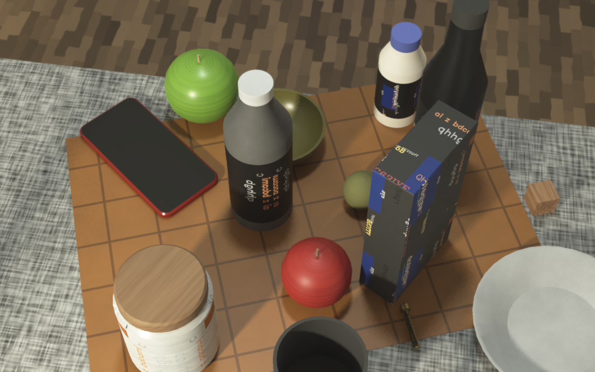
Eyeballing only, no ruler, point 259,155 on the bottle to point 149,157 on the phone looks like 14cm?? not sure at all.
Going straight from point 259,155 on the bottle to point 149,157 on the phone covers 18.7cm.
